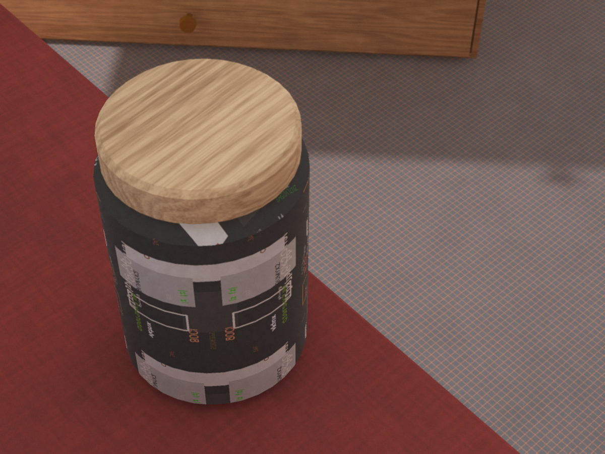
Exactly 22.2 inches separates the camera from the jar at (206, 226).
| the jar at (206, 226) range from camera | 22.2 inches |
